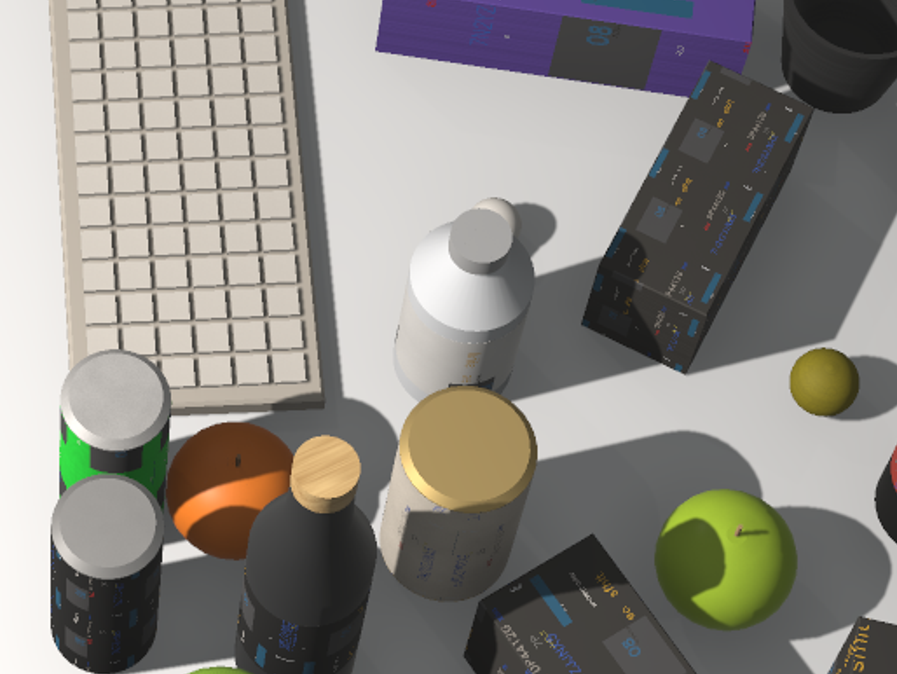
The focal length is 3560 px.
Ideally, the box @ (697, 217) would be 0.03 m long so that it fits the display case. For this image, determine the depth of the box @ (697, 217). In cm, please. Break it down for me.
Physical size ≈ 15.2 cm
Edge pixels: (628, 346), (763, 86)
Size in the image = √((763 − 628)² + (346 − 86)²) = 293 px
Distance from the camera = focal length × physical size / size in the image = 3560 × 15.2 / 293 = 184.7 cm
